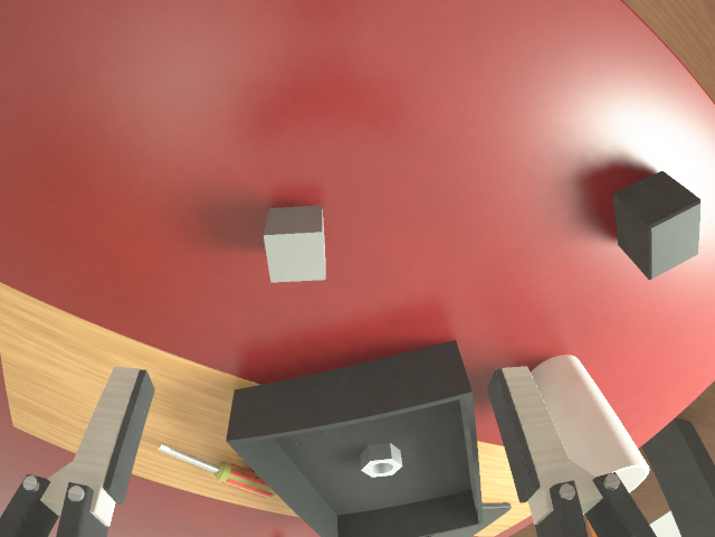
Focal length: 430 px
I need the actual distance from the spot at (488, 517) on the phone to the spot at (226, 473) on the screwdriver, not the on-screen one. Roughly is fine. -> 0.35 m
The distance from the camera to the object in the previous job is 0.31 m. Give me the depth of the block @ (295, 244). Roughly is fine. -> 0.21 m
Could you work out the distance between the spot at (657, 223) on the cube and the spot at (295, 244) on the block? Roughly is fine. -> 0.2 m
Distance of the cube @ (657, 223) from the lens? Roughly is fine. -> 0.2 m
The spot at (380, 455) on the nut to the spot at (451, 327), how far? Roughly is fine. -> 0.14 m
